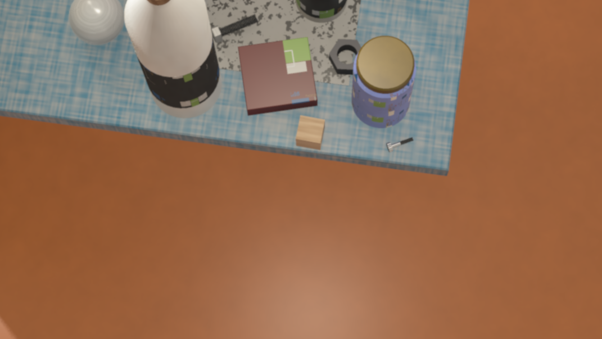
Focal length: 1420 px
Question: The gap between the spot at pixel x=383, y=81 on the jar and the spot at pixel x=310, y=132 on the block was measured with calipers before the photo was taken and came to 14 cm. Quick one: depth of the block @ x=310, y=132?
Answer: 167 cm

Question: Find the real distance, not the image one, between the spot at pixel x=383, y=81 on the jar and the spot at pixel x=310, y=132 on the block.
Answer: 14 cm

